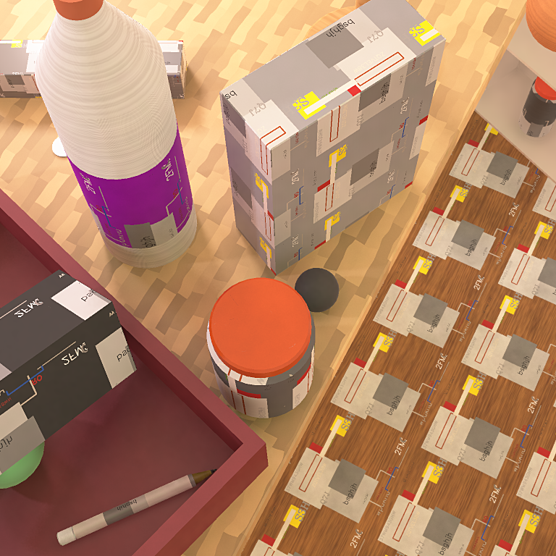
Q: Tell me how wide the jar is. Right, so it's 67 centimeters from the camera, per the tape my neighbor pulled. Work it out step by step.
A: Distance from the camera = 67.0 cm, as given
Edge pixels: (208, 348), (314, 348)
Span in pixels = 314 - 208 = 106 px
Focal length ≈ 890 px
Real span = distance from the camera · span in pixels / focal length = 67.0 · 106 / 890 = 8.0 cm
